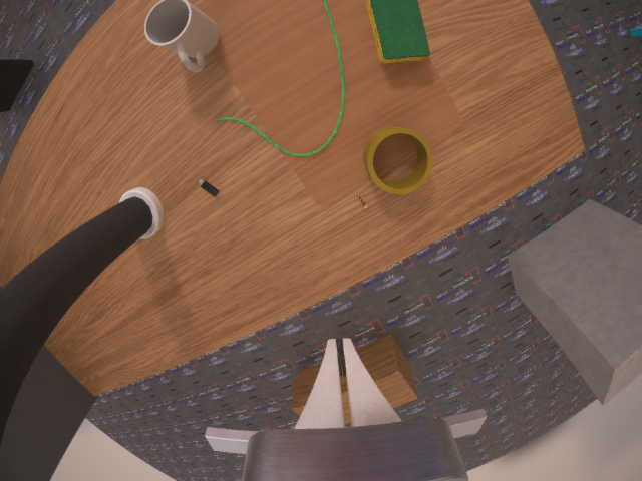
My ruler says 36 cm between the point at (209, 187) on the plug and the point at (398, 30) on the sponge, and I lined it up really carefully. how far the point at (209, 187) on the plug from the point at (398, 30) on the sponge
36 cm, going by the figure you gave.
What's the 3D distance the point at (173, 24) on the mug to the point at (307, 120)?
I get 25.3 cm.
